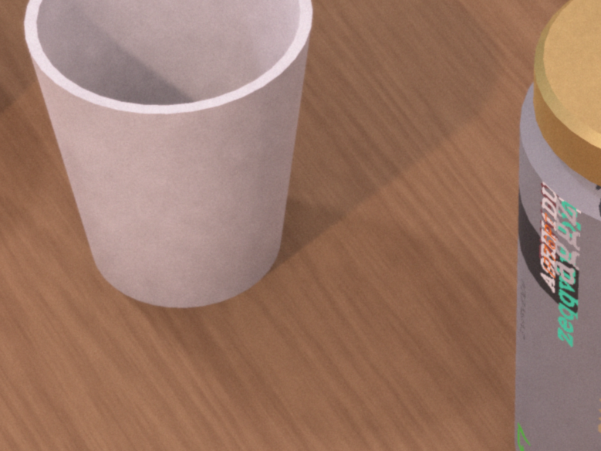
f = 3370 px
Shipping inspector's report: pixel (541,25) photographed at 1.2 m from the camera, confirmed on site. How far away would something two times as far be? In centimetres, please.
240
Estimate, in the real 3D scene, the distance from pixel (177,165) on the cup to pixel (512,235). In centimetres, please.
13.5
